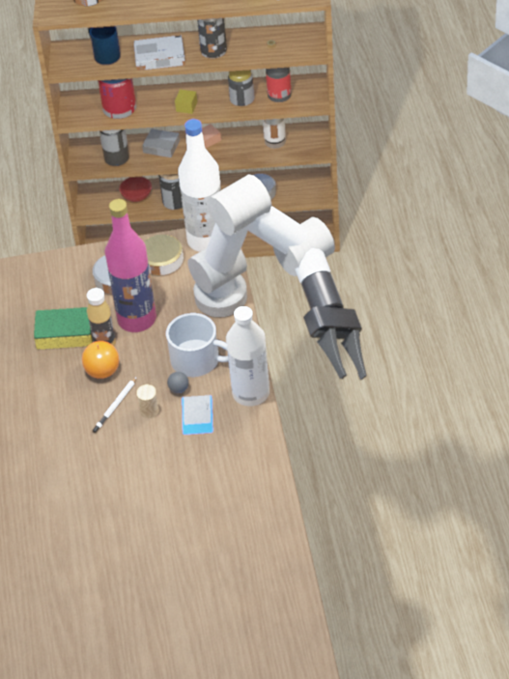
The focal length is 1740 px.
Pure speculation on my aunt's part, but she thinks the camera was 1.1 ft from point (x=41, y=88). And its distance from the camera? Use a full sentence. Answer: Point (x=41, y=88) is at a depth of 17.2 ft.
